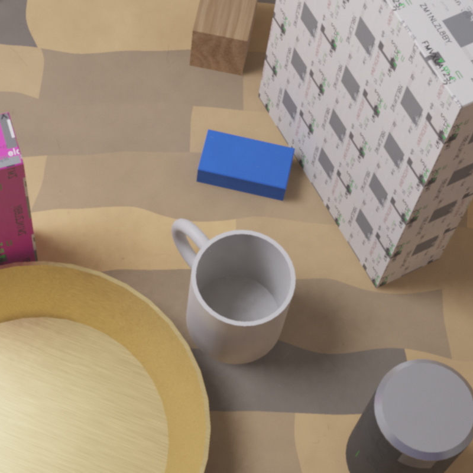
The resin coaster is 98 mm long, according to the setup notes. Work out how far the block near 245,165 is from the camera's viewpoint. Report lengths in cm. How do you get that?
Real size: about 6.8 cm
Edge pixels: (202, 155), (288, 174)
Apparent size = sqrt((288 - 202)^2 + (174 - 155)^2) = 88 px
Focal length: about 1290 px
Distance from the camera = focal length * real size / apparent size = 1290 * 6.8 / 88 = 99.7 cm
